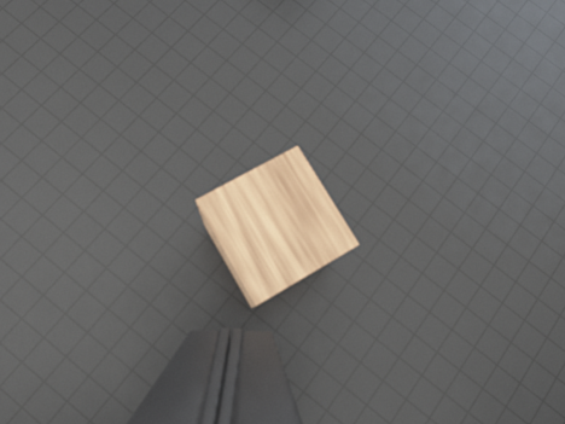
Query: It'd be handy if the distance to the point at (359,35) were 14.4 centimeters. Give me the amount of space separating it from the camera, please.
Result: 16.8 centimeters
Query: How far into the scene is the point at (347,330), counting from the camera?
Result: 13.9 centimeters
